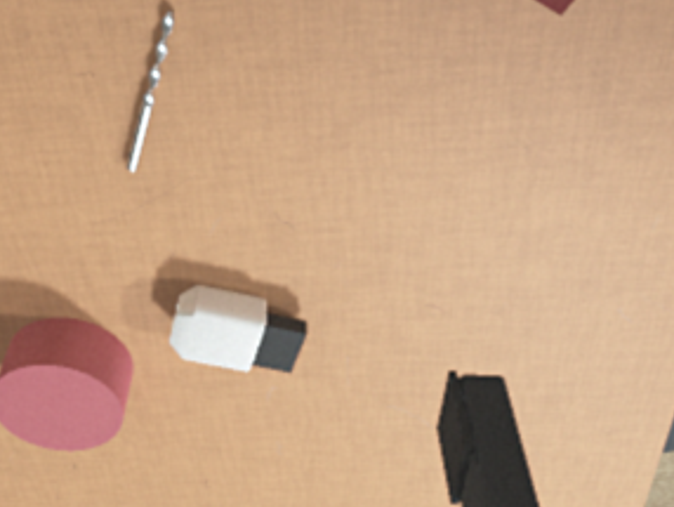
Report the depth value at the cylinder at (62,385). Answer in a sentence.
The camera sees the cylinder at (62,385) at a depth of 0.301 m.

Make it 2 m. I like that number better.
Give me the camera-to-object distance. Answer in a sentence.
Relative to the camera, the cylinder at (62,385) sits at a depth of 0.301 m.

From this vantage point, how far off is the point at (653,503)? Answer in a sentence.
The camera sees the point at (653,503) at a depth of 1.979 m.

